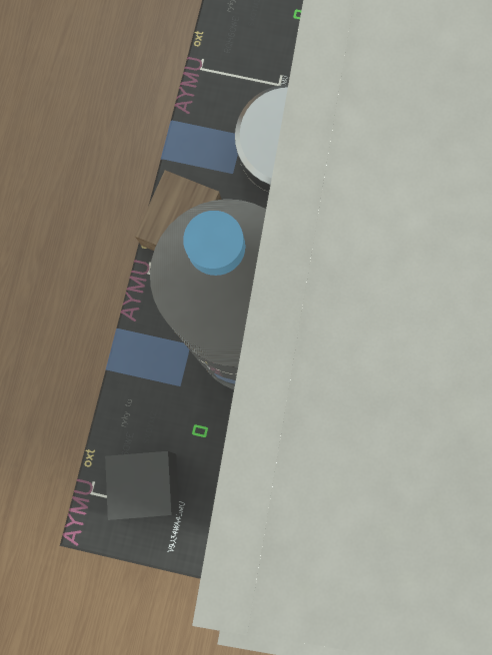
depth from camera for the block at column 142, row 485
approximately 77.9 cm
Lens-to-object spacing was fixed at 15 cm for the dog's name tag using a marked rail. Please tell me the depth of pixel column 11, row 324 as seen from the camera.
approximately 158.6 cm
